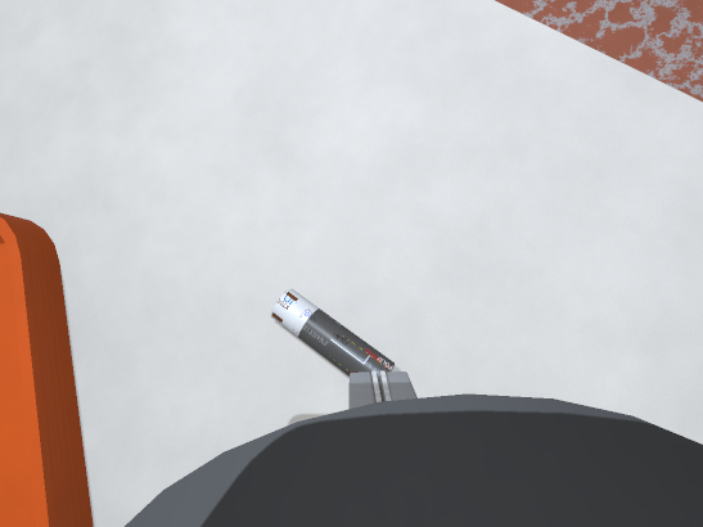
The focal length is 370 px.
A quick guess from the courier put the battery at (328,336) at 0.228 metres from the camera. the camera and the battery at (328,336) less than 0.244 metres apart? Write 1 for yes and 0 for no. 1
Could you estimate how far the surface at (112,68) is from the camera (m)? 0.246 metres
